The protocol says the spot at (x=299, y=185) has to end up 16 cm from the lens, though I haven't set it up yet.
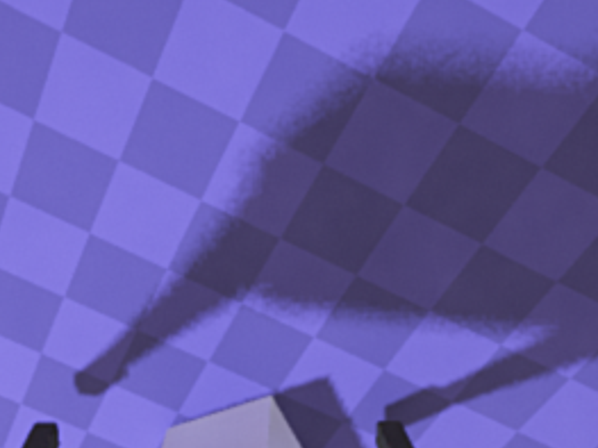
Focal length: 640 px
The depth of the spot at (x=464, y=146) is 14.6 cm.
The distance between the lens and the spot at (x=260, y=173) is 14.9 cm.
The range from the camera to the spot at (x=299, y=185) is 15 cm.
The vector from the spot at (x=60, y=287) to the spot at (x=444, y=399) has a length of 10.7 cm.
